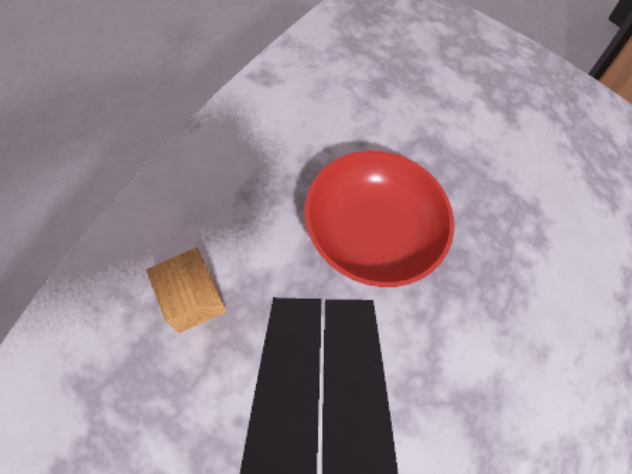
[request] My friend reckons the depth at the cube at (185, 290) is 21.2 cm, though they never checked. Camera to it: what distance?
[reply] 22.1 cm.
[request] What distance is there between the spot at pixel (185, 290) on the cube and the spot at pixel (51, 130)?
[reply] 159.7 cm.
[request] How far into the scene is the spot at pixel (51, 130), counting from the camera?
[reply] 140.3 cm.
